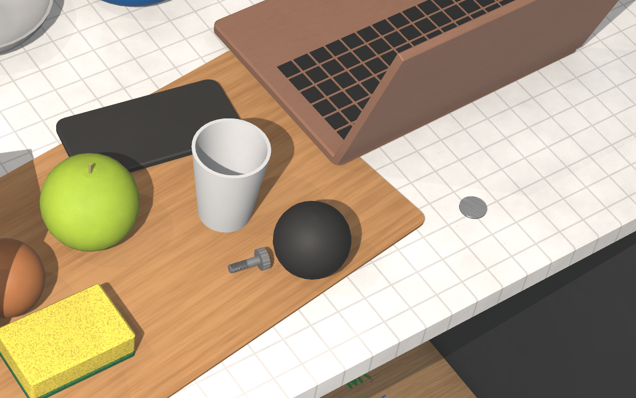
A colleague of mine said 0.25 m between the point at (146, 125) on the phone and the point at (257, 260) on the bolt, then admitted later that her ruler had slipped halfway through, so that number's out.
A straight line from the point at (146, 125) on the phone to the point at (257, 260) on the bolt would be 0.18 m long.
